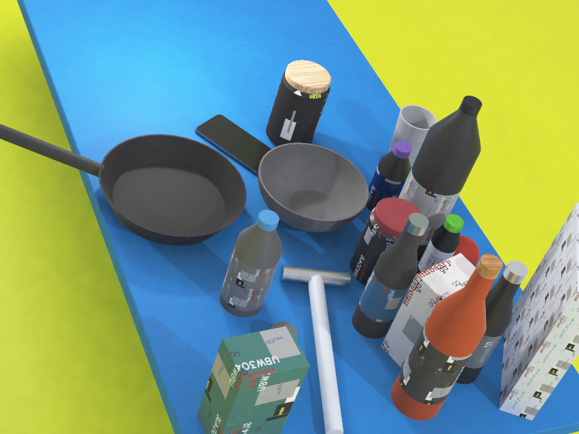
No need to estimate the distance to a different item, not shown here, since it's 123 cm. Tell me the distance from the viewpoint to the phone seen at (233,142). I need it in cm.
185 cm
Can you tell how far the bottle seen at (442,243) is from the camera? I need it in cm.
167 cm
